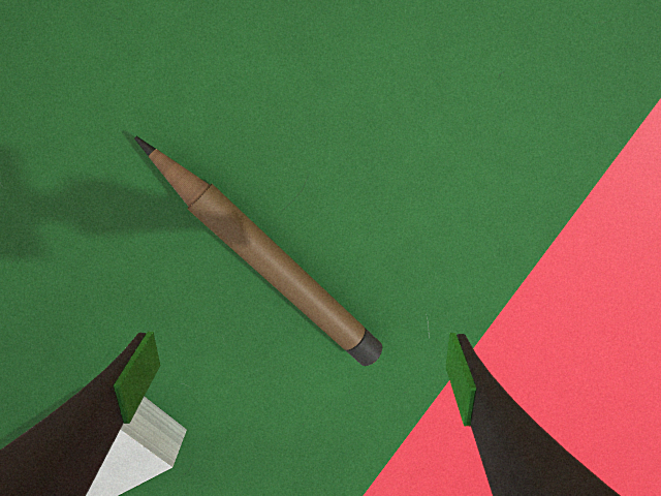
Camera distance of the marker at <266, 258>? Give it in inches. 7.3
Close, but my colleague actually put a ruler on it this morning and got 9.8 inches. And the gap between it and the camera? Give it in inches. 9.8
